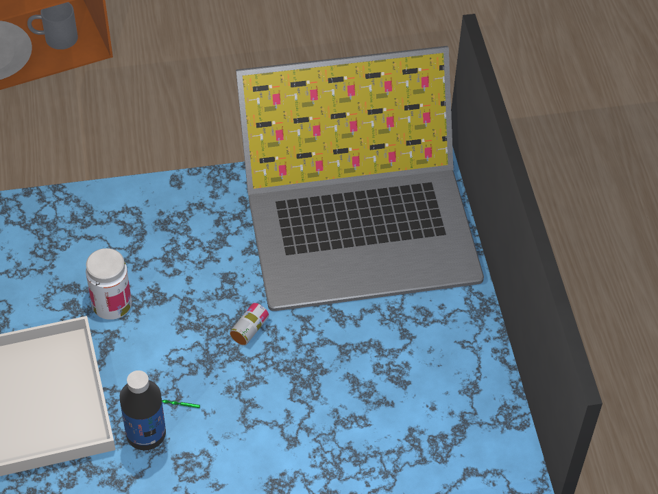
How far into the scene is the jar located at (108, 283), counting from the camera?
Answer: 2.28 m.
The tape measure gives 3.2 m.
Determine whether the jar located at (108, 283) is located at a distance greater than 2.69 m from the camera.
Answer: Yes.
